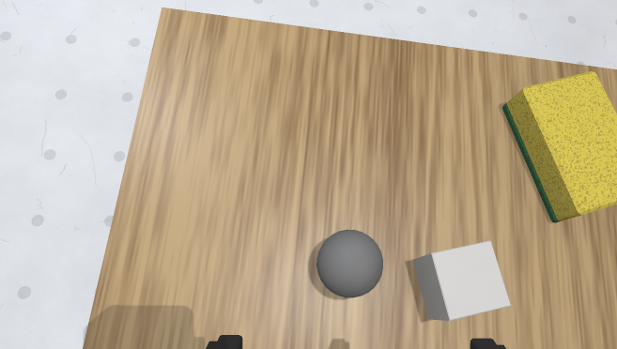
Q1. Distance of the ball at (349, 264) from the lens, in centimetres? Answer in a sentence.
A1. The camera is separated from the ball at (349, 264) by 25 cm.

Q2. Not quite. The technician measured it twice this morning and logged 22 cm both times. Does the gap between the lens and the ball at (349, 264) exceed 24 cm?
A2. no

